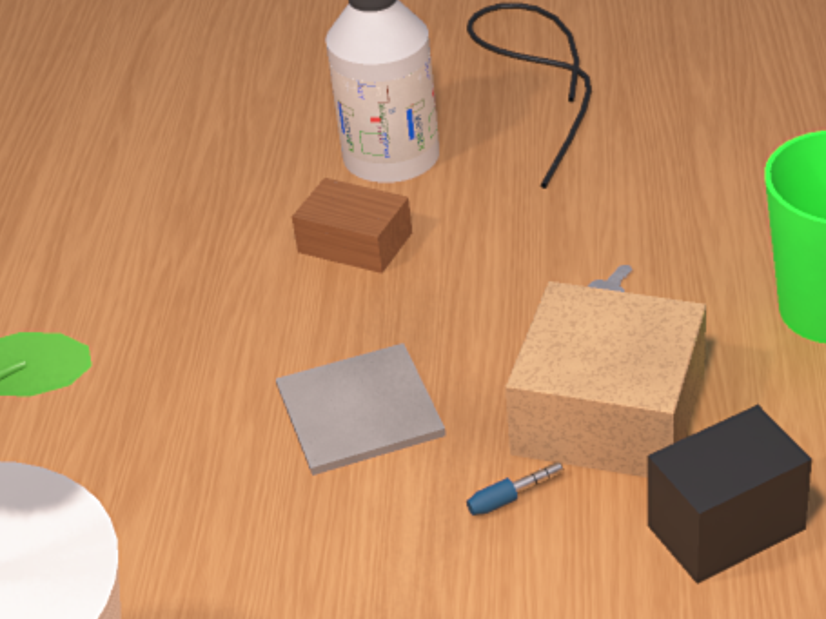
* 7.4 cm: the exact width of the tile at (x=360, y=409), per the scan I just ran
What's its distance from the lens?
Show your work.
Real size = 7.4 cm (from the question)
Endpoints: (293, 427), (423, 388)
Size in pixels = √((423 − 293)² + (427 − 388)²) = 136 px
Focal length ≈ 1710 px
Distance = focal length × real size / size in pixels = 1710 × 7.4 / 136 = 93.0 cm
